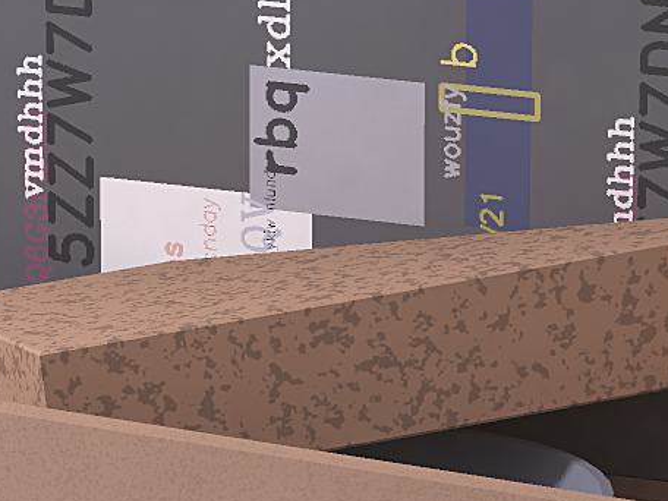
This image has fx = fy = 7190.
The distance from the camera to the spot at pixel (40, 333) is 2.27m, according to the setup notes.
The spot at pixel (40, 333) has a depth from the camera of 2.27m.
